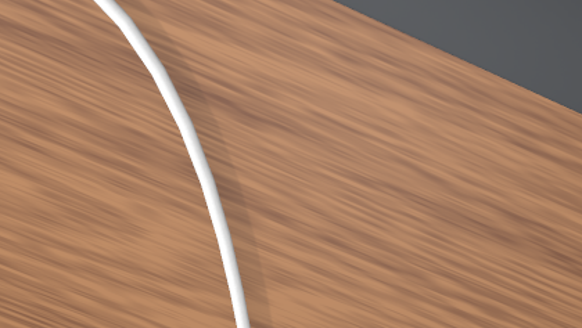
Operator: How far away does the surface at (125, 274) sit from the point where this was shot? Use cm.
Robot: Looks like 21.7 cm.
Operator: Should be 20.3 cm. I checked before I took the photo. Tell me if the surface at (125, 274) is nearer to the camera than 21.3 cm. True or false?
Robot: true
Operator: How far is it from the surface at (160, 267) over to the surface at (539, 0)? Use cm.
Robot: I get 13 cm.
